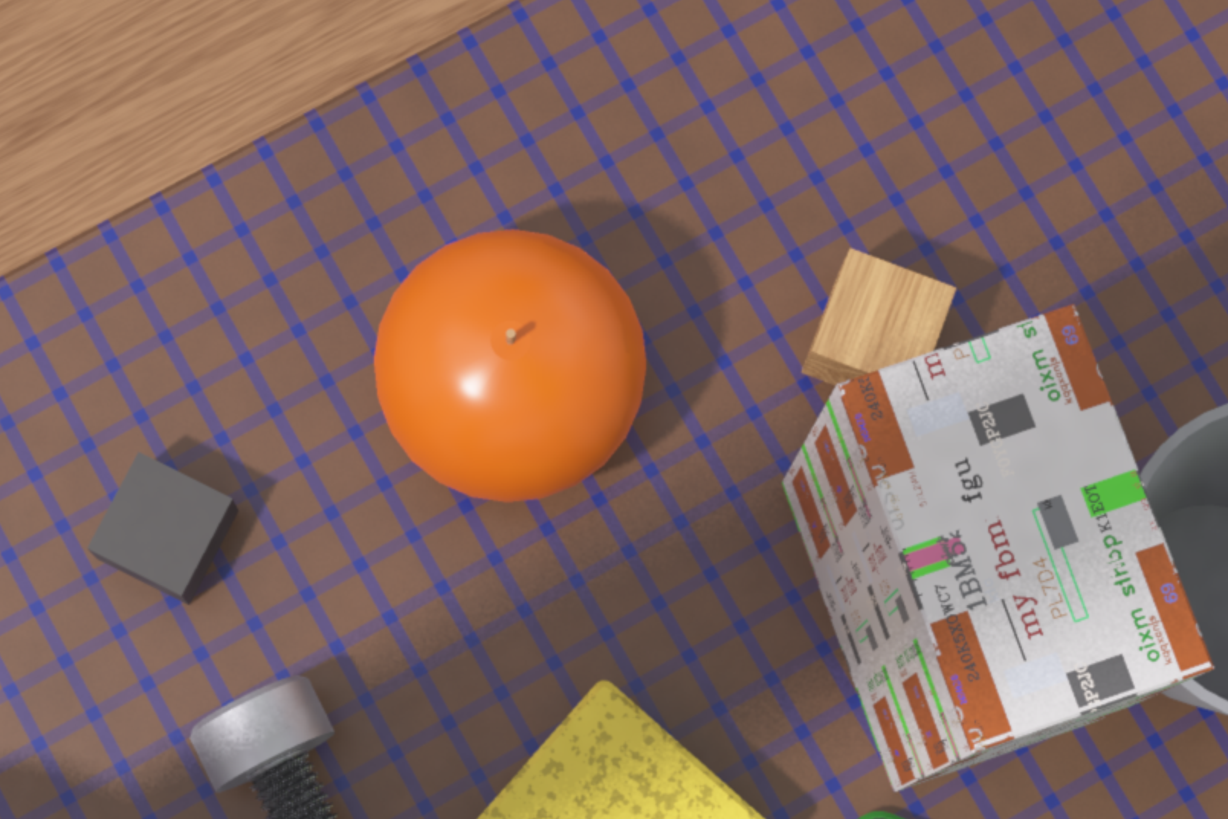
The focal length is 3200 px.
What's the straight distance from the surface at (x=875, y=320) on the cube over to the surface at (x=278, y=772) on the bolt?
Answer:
21.8 centimeters
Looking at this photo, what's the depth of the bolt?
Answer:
91.6 centimeters
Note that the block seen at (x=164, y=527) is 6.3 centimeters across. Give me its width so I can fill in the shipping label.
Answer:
6.3 centimeters
